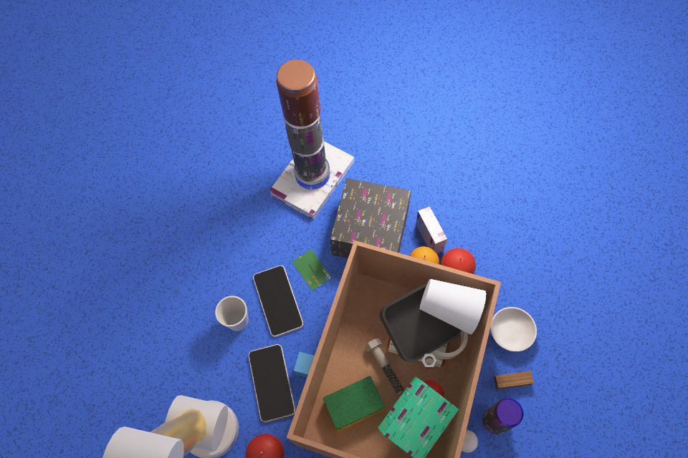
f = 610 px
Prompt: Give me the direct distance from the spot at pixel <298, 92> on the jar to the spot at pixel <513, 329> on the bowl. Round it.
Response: about 68 centimetres

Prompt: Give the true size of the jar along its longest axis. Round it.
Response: about 13 centimetres

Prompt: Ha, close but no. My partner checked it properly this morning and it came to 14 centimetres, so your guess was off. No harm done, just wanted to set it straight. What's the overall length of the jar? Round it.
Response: 14 centimetres

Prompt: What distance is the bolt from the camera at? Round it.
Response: about 137 centimetres

